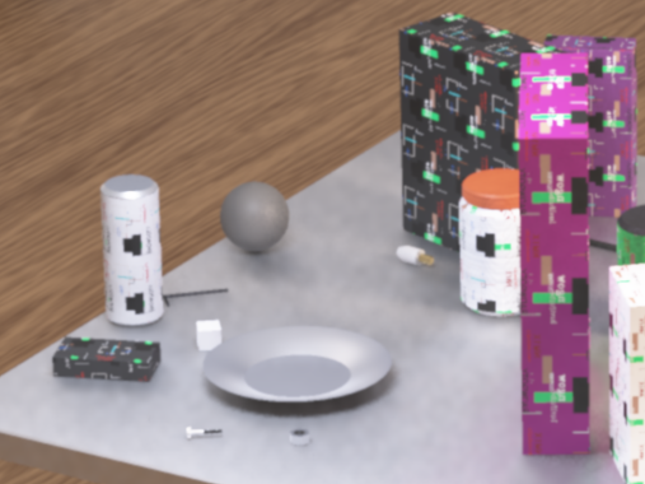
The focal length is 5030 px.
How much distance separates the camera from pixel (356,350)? Looks like 4.57 m.
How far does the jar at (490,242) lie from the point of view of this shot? Estimated at 4.63 m.
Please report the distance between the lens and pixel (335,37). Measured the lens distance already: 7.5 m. The answer is 7.5 m.
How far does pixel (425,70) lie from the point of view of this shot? It's 4.75 m away.
